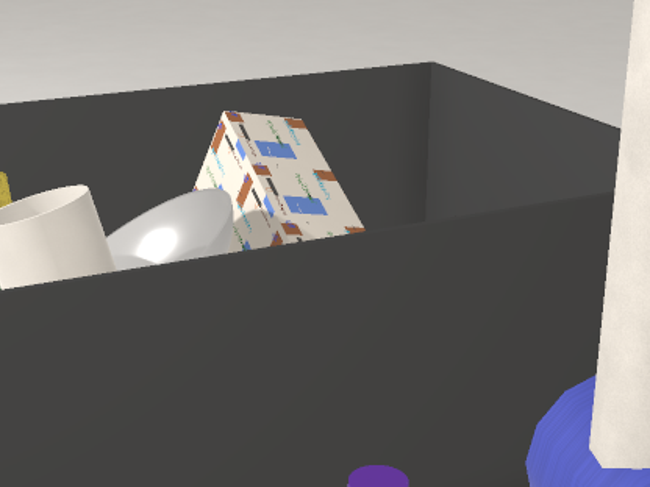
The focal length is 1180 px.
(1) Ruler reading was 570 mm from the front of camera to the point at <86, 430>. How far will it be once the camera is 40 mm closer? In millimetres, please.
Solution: 530 mm
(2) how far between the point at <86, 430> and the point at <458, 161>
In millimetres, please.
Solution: 507 mm
